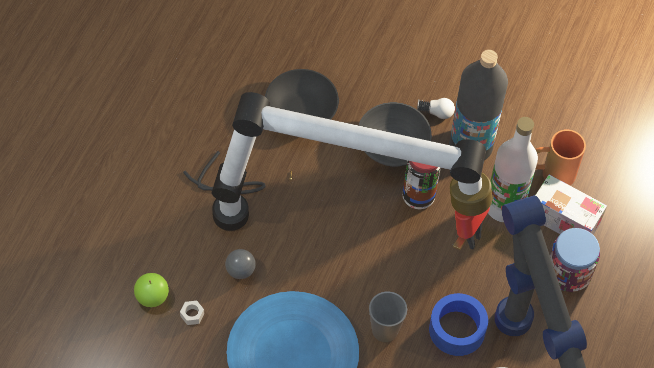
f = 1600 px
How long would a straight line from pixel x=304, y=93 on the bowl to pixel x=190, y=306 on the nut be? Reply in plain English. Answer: Roughly 1.7 feet in a straight line.
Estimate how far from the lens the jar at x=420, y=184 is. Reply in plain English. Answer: It's 9.9 feet away.
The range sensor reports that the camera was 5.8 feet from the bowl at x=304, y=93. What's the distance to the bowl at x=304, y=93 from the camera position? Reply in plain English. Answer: Using the given value, 5.8 feet.
